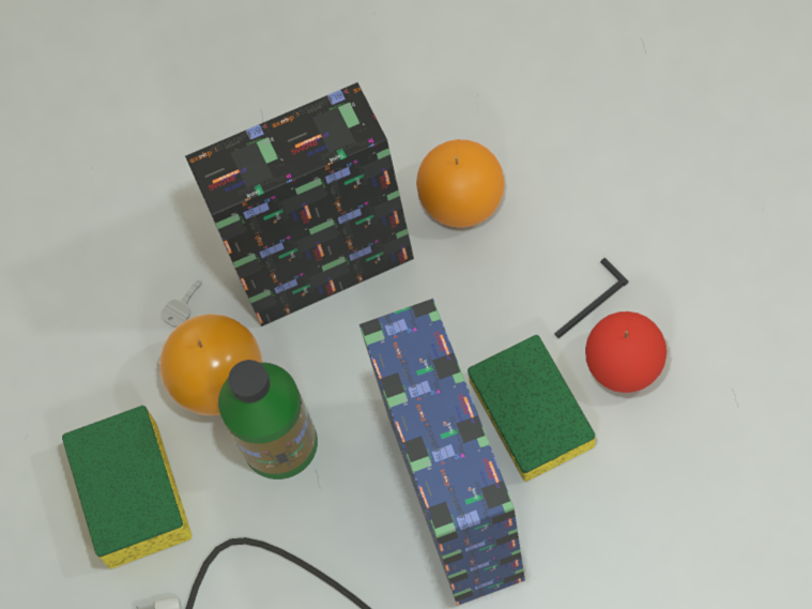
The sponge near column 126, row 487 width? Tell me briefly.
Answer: 8 centimetres, roughly.
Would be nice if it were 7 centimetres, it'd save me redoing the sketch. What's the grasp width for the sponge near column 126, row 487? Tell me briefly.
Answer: Maybe 8 centimetres.
